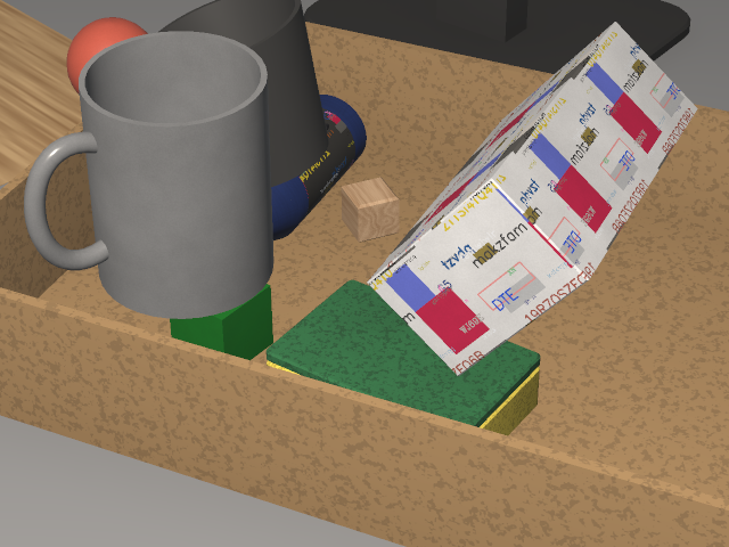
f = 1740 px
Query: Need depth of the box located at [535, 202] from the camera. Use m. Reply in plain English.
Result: It's 0.756 m away.
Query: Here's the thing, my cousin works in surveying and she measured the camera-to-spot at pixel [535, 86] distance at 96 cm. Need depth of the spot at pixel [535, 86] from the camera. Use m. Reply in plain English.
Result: Based on your figure, 0.96 m.
